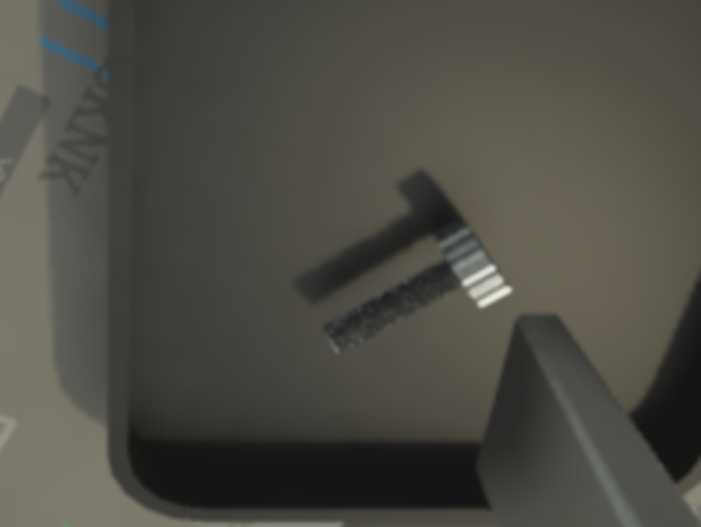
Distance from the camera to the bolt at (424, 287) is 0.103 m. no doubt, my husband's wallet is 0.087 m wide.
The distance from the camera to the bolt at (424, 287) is 0.103 m.
